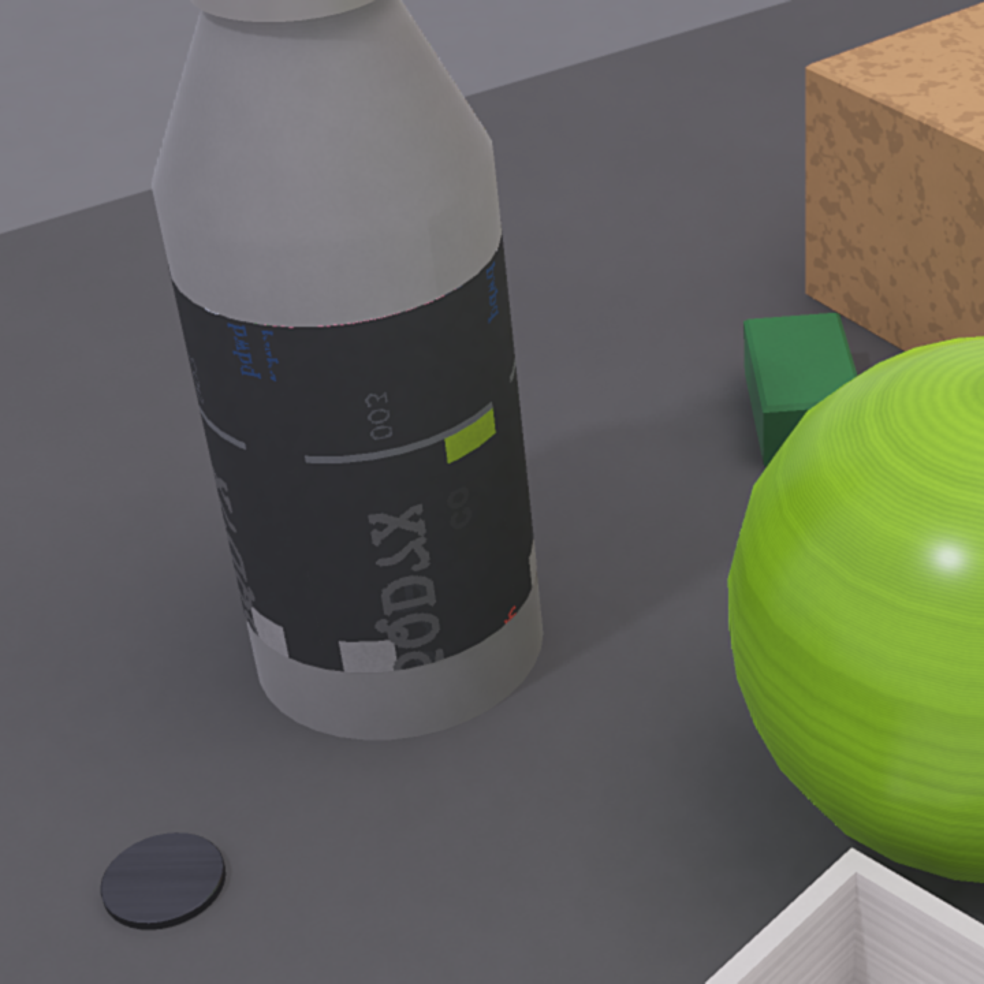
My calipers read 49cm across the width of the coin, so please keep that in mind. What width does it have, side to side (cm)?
That 49cm doesn't fit this picture. I'd estimate 1.9cm.

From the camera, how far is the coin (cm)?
29.9cm.

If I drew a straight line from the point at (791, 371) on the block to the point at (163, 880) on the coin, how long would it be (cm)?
15.9cm.

